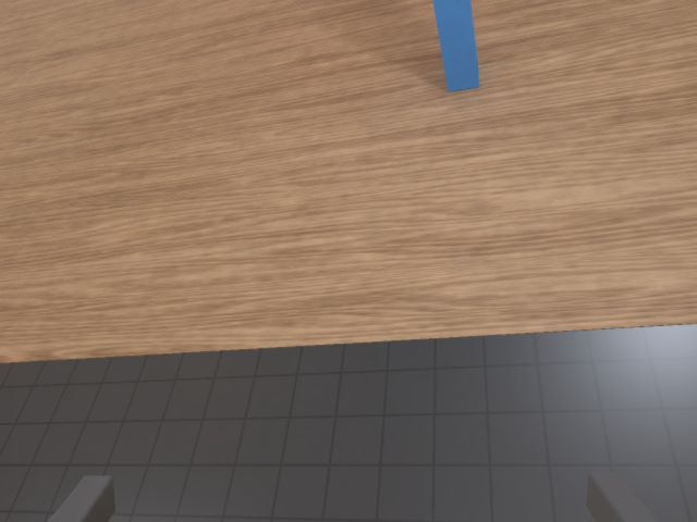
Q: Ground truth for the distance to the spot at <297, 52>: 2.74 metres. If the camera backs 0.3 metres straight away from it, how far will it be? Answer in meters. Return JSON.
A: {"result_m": 3.04}
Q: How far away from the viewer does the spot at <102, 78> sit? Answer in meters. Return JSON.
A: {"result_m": 3.12}
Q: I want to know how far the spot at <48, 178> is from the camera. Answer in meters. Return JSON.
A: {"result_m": 2.61}
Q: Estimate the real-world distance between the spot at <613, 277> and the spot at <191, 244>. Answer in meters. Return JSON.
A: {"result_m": 1.34}
